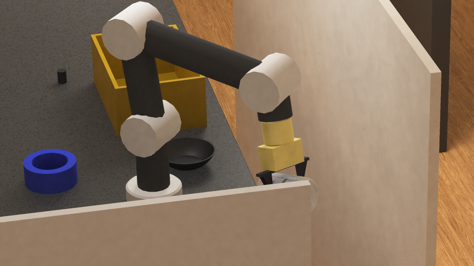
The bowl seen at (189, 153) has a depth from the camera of 3.94 meters.
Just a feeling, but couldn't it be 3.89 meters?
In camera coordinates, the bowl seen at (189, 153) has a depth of 3.94 meters.
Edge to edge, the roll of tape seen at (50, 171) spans 0.11 meters.
